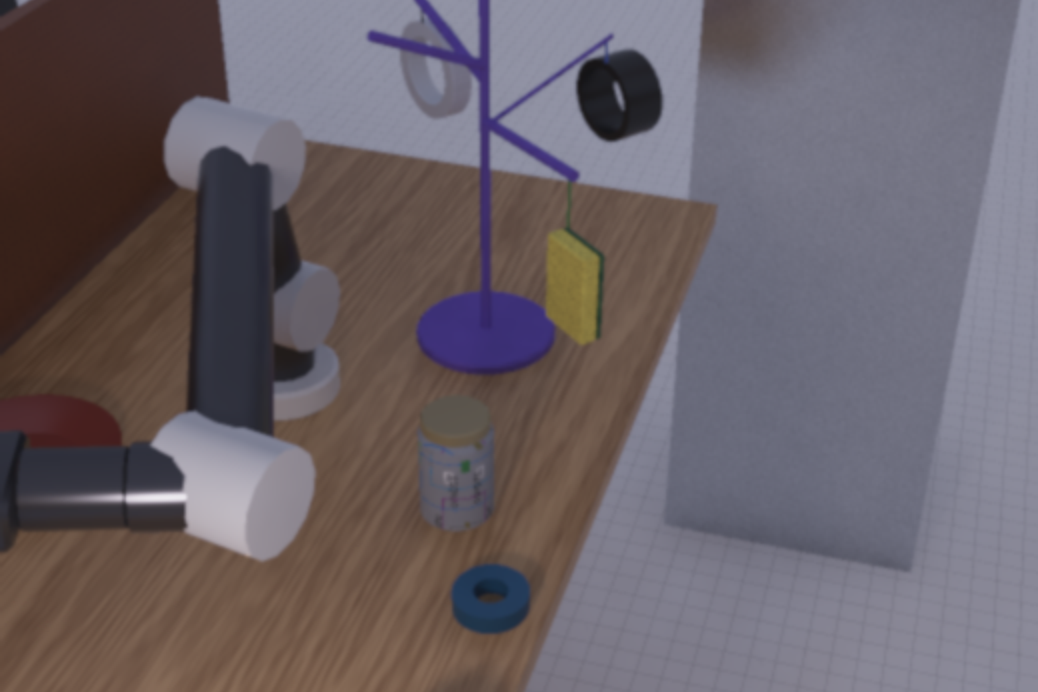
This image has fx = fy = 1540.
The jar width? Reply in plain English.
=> Looks like 0.07 meters.
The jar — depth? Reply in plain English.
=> I'd estimate 1.42 meters.
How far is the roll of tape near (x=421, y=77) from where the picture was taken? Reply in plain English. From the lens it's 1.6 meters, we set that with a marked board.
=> It's 1.6 meters away.
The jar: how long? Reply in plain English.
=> 0.12 meters end to end.
